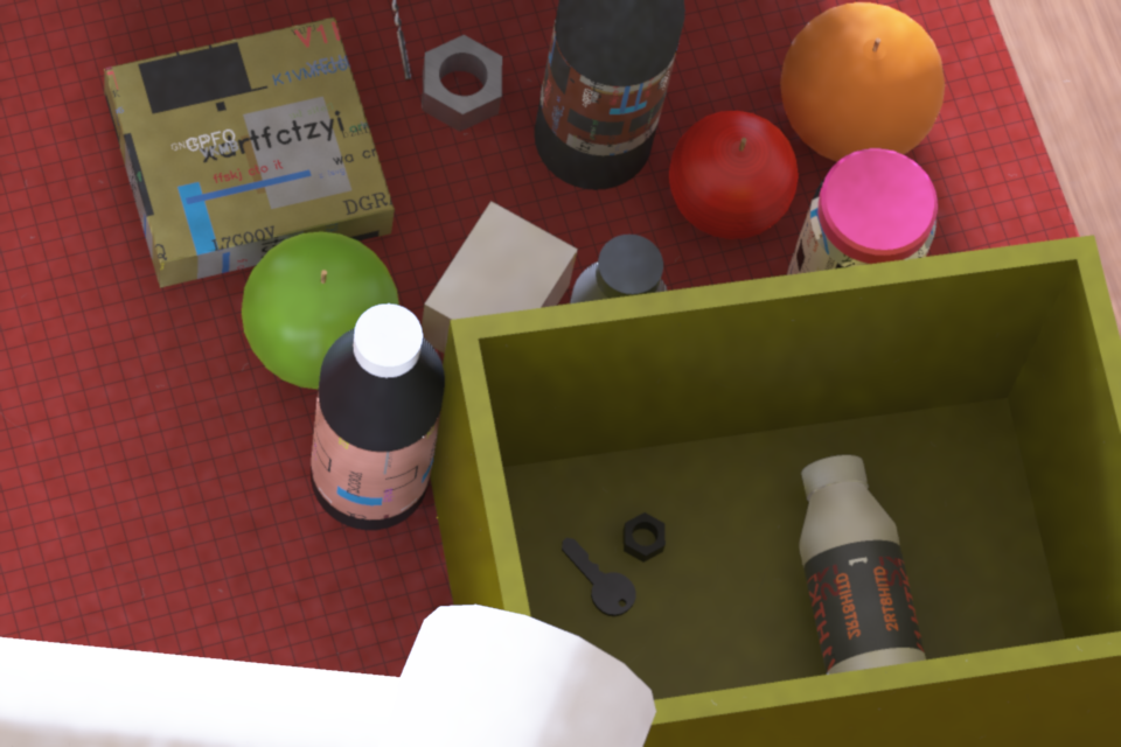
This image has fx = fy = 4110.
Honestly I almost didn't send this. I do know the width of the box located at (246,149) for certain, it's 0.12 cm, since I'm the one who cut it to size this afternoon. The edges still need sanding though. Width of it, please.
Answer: 0.12 cm can't be right. It looks like about 0.12 metres.
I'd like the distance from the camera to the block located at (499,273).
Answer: The camera is 1.99 metres from the block located at (499,273).
